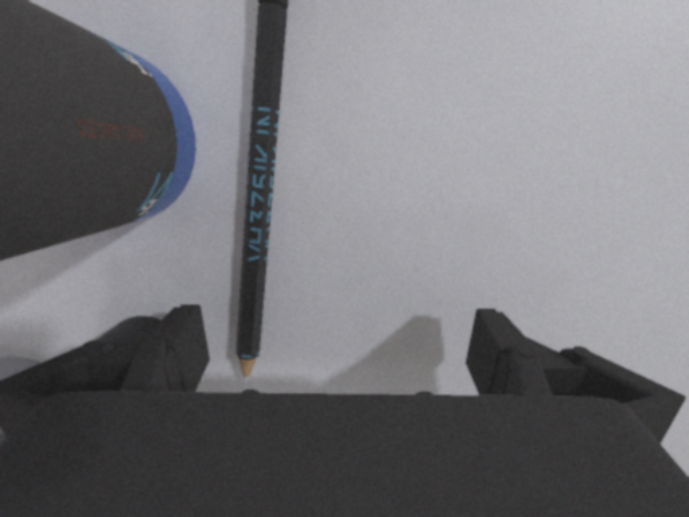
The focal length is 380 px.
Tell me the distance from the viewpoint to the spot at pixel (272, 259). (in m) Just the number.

0.14

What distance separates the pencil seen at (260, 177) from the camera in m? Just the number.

0.124

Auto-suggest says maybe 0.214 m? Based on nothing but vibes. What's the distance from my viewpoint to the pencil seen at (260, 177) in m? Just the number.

0.124

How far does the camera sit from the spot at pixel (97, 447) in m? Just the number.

0.056

